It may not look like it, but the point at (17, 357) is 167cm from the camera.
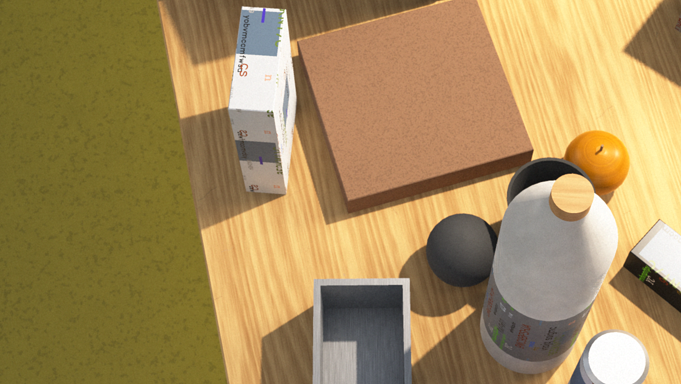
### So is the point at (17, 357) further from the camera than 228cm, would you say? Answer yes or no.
No

